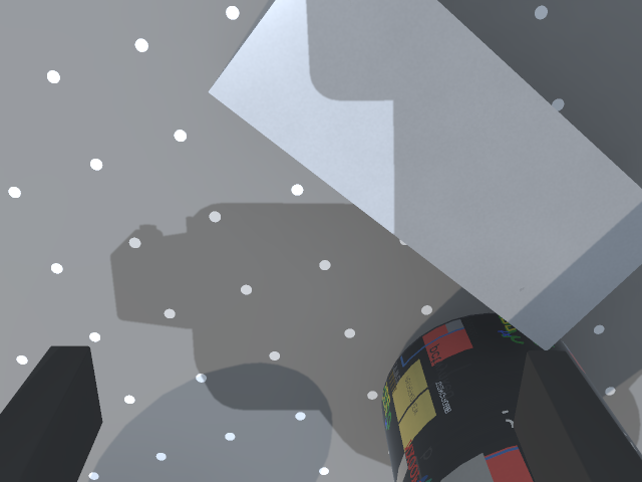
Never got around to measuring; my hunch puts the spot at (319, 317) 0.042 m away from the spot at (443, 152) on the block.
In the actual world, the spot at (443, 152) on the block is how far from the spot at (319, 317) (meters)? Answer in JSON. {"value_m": 0.075}
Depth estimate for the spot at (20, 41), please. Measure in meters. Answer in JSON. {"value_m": 0.17}
